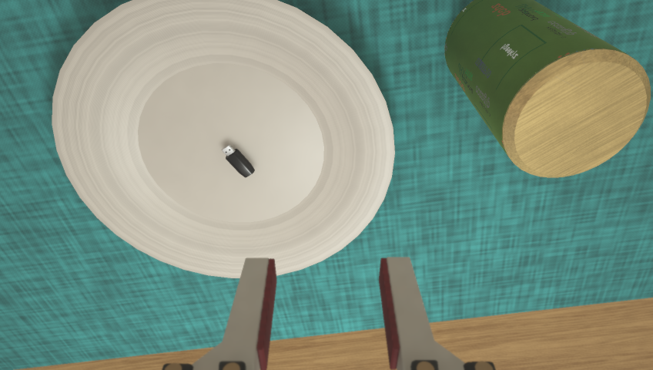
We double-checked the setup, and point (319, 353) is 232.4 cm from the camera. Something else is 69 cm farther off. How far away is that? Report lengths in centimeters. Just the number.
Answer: 301.4
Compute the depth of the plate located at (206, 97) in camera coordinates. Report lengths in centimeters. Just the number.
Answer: 43.4
